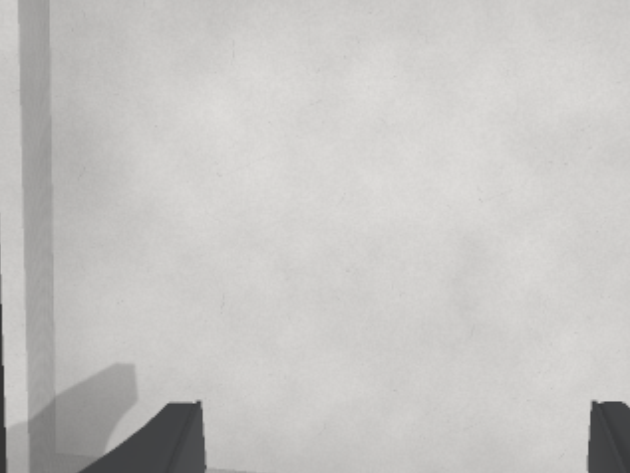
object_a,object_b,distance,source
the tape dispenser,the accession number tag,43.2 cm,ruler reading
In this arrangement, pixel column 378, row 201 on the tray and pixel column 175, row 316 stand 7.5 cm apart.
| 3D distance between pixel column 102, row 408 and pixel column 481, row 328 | 12.7 cm. |
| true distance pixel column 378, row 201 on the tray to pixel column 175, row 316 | 7.5 cm. |
